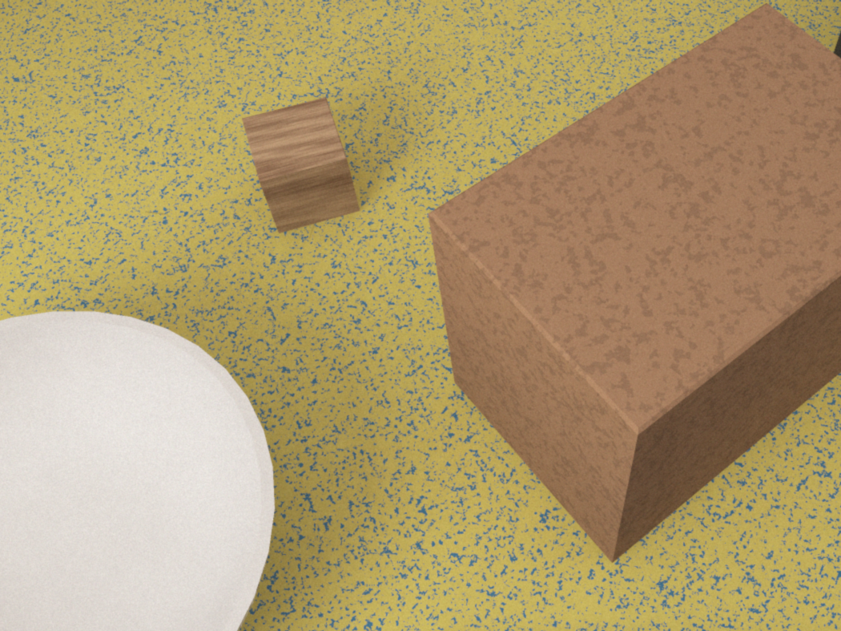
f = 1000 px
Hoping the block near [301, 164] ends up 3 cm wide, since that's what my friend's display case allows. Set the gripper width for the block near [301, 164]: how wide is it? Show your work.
Depth: about 29.5 cm
Edges: (257, 176), (345, 152)
Apparent span = sqrt((345 - 257)^2 + (176 - 152)^2) = 91 px
True span = depth * apparent span / focal length = 29.5 * 91 / 1000 = 2.7 cm
